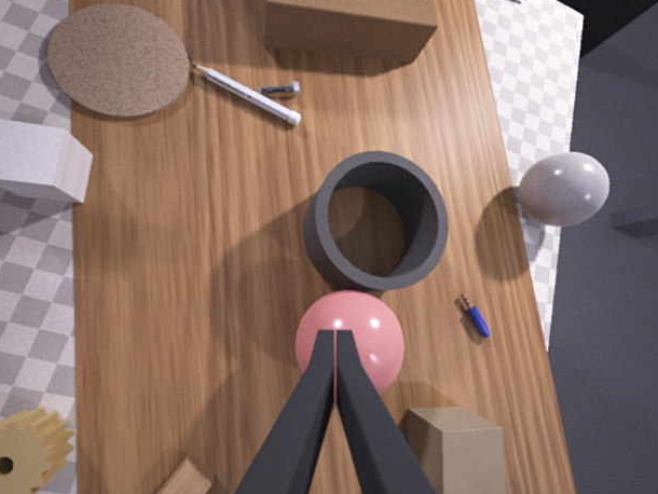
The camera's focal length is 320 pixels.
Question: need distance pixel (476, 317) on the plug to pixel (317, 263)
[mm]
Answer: about 136 mm

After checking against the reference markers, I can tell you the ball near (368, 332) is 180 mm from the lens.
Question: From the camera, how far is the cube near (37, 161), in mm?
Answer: about 185 mm

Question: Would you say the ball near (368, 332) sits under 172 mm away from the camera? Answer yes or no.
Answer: no

